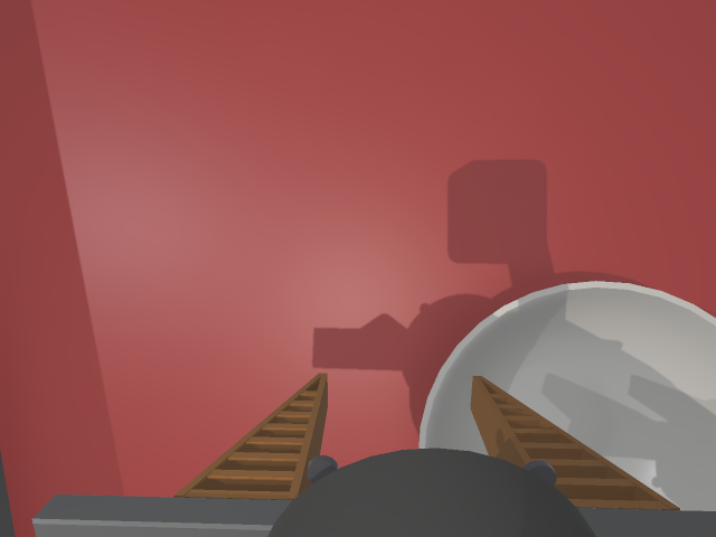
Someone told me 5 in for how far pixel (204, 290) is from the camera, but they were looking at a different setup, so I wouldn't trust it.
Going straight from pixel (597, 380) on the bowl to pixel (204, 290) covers 10 in.
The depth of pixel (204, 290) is 10 in.
